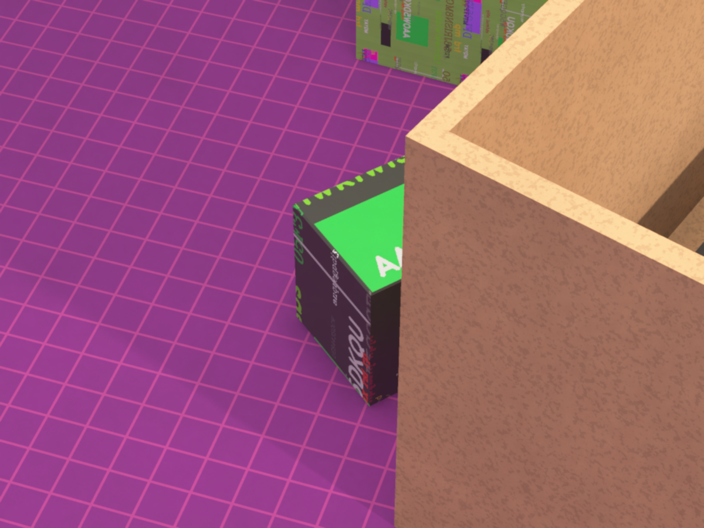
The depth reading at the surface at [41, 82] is 921 mm.
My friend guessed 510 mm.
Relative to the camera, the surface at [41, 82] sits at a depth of 921 mm.
